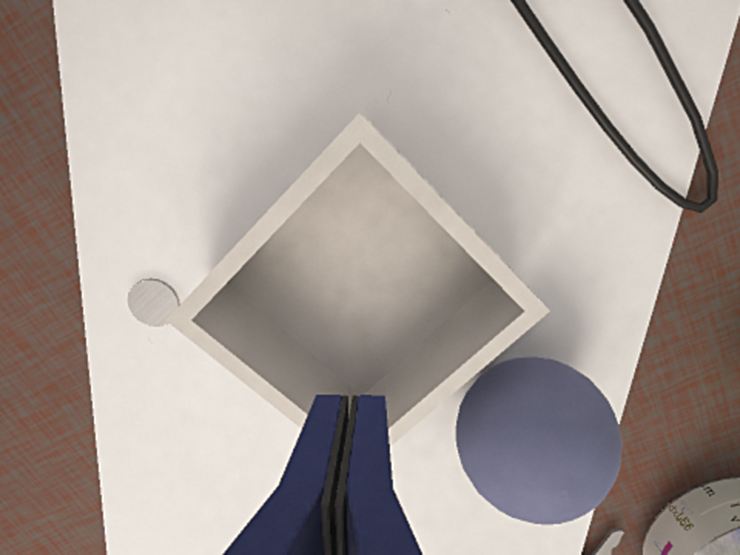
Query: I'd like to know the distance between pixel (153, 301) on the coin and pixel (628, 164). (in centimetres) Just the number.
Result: 20.3
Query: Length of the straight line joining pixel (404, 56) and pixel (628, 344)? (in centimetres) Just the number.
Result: 15.6
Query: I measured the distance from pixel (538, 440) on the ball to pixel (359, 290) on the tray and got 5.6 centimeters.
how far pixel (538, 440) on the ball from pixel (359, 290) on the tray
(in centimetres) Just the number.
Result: 5.6
